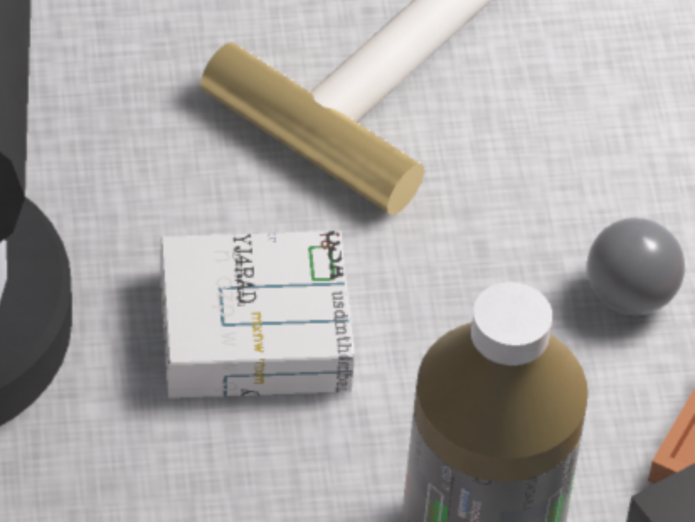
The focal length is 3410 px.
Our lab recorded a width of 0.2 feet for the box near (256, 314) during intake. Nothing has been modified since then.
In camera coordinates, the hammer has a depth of 4 feet.
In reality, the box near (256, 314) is 0.2 feet wide.
